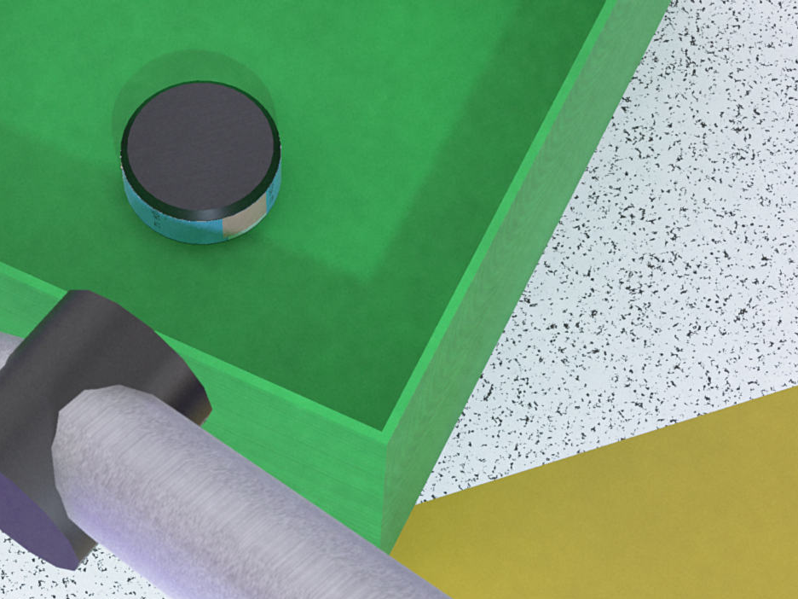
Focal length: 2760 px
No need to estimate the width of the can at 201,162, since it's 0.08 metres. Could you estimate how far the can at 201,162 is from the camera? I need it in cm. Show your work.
Physical size ≈ 8.0 cm (given)
Edge pixels: (121, 162), (280, 162)
Size in the image = 280 - 121 = 159 px
Depth = focal length * physical size / size in the image = 2760 * 8.0 / 159 = 138.9 cm
